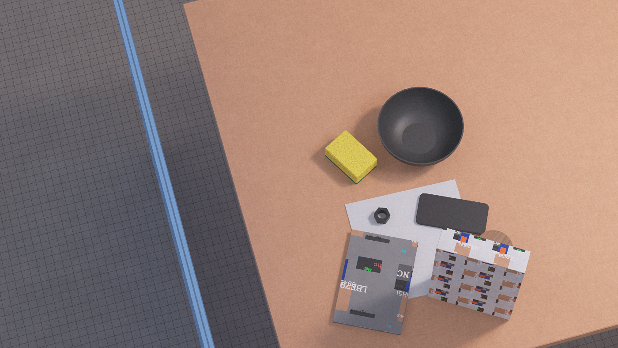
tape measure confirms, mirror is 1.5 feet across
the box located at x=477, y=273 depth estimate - 10.4 feet
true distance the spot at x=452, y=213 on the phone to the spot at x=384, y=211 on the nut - 0.5 feet
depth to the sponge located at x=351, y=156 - 11.5 feet
